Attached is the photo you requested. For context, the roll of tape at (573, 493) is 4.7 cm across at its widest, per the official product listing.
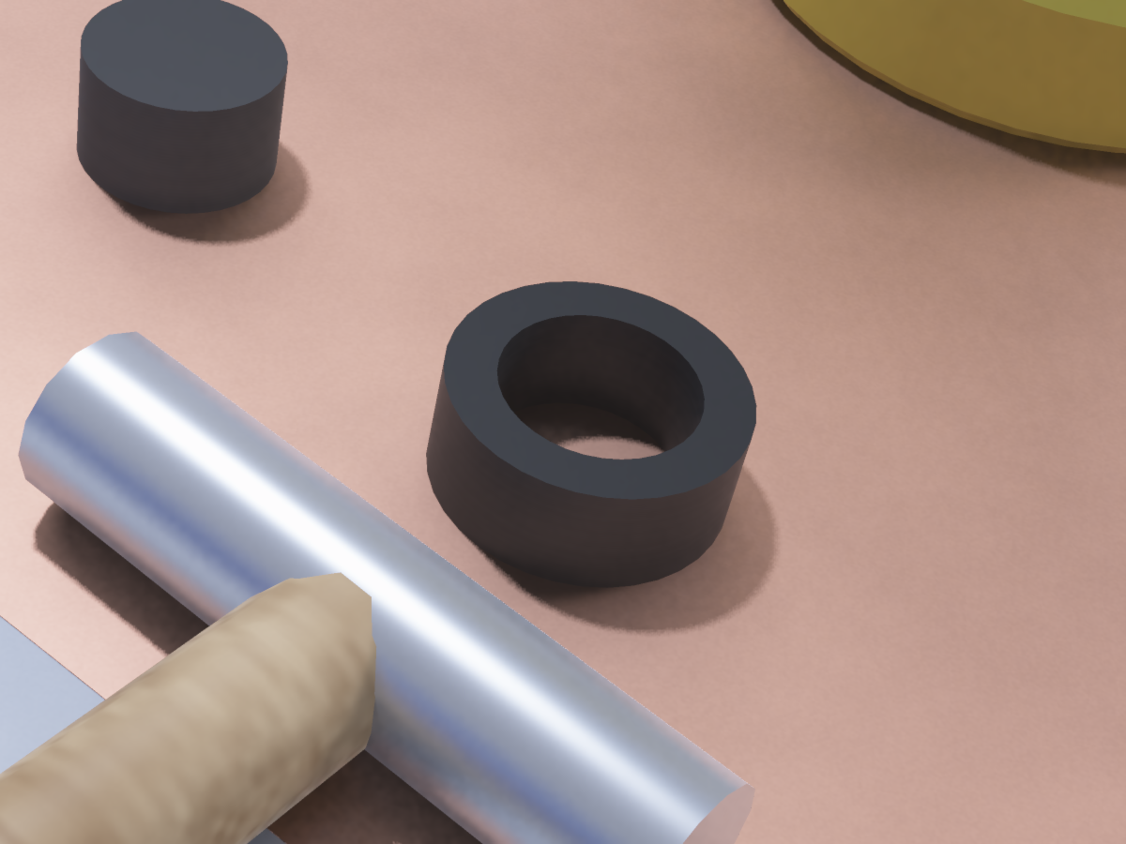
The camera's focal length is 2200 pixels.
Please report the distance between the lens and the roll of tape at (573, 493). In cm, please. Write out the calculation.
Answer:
True size ≈ 4.7 cm (from the question)
Endpoints: (438, 388), (737, 480)
Apparent size = √((737 - 438)² + (480 - 388)²) = 313 px
Distance from the camera = focal length · true size / apparent size = 2200 · 4.7 / 313 = 33.0 cm
